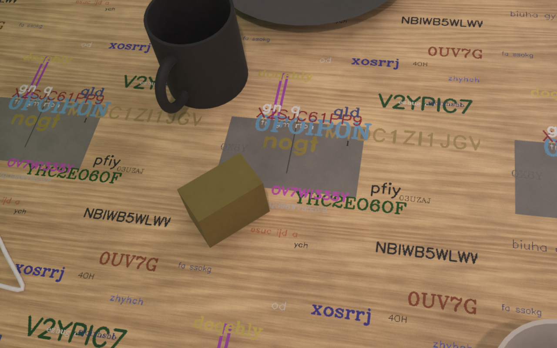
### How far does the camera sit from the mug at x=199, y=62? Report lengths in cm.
58.1

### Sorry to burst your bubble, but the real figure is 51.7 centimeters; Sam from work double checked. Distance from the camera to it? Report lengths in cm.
51.7

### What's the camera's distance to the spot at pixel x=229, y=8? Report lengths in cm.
53.9

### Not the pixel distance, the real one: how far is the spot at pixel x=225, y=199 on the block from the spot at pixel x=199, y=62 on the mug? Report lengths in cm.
12.5

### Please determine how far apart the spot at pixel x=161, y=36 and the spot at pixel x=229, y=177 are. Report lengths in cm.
16.4

